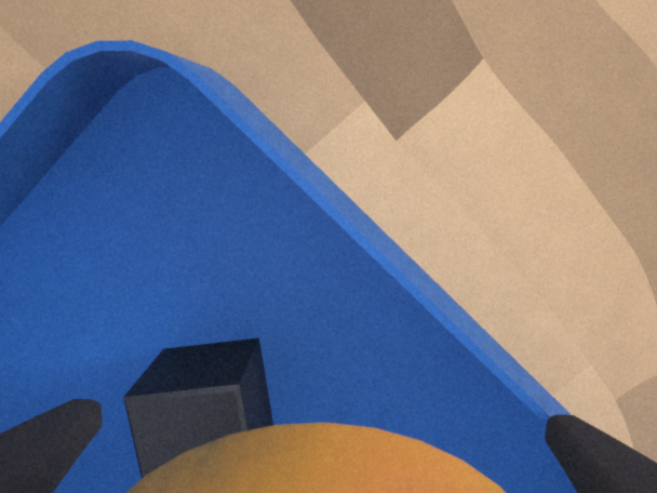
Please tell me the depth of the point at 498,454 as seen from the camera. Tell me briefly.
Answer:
About 7 inches from the camera.
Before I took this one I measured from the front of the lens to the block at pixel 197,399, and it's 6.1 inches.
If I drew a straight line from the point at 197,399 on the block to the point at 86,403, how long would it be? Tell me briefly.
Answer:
1.1 inches
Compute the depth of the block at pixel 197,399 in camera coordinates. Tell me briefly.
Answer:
Depth: 6.1 inches.
